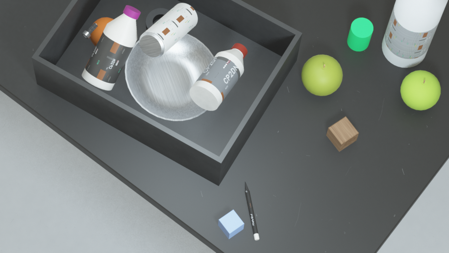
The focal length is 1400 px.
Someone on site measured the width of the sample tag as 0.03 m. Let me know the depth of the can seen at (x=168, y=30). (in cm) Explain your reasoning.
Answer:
Actual size: about 5.2 cm
Opposite edges: (159, 19), (178, 41)
Apparent size = sqrt((178 - 159)^2 + (41 - 19)^2) = 29 px
Distance from the camera = focal length * actual size / apparent size = 1400 * 5.2 / 29 = 251.0 cm
